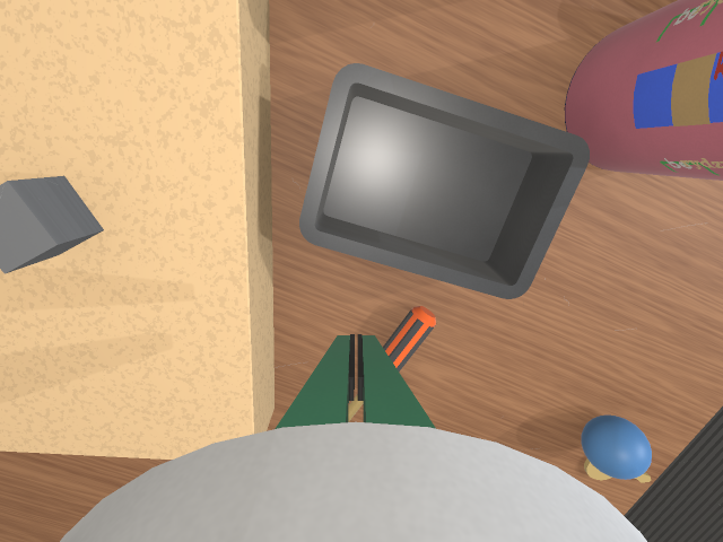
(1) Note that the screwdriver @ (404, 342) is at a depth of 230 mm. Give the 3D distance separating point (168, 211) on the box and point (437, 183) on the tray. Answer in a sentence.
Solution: Point (168, 211) on the box and point (437, 183) on the tray are 144 mm apart.
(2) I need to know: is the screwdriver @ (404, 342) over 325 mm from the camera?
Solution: No.
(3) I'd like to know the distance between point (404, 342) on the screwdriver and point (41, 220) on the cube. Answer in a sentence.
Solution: Going straight from point (404, 342) on the screwdriver to point (41, 220) on the cube covers 188 mm.
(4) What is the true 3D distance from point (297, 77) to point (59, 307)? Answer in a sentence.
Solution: Between point (297, 77) and point (59, 307), the distance is 173 mm.
